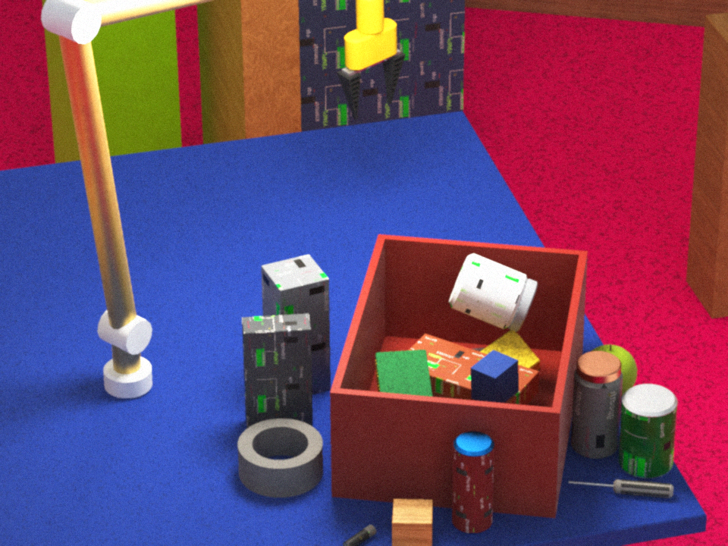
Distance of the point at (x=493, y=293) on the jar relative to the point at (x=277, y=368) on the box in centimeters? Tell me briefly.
Roughly 32 cm in a straight line.
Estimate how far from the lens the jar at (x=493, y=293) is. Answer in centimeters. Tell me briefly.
Close to 350 cm.
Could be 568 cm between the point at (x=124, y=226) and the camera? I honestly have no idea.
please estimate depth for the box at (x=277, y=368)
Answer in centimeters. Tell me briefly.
Estimated at 346 cm.
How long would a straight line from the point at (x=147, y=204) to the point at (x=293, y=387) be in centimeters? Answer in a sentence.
They're about 68 cm apart.
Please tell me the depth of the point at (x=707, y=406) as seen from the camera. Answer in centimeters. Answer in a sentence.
It's 495 cm away.
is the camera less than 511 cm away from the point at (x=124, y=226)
yep
